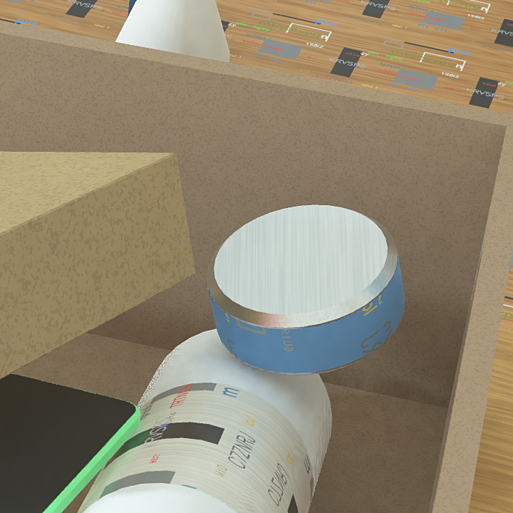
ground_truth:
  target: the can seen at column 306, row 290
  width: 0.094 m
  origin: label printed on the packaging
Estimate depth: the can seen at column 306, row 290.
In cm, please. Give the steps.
Actual size ≈ 9.4 cm (given)
Endpoints: (212, 305), (400, 274)
Apparent size = √((400 - 212)² + (305 - 274)²) = 191 px
Focal length ≈ 2180 px
Distance from the camera = focal length · actual size / apparent size = 2180 · 9.4 / 191 = 107.3 cm
